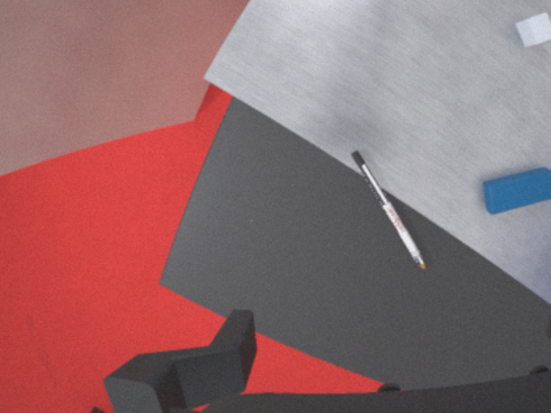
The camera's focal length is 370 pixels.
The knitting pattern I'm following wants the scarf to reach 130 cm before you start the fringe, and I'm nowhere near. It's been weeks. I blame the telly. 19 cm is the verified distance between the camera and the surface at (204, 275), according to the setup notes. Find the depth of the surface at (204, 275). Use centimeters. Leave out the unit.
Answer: 19
